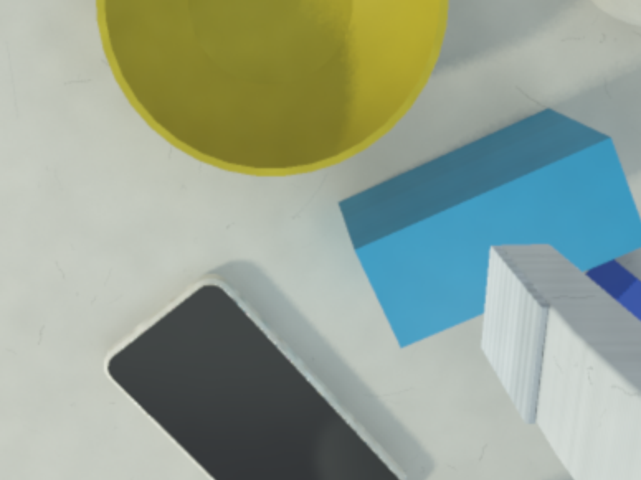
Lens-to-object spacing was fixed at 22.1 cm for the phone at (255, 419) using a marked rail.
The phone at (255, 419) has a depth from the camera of 22.1 cm.
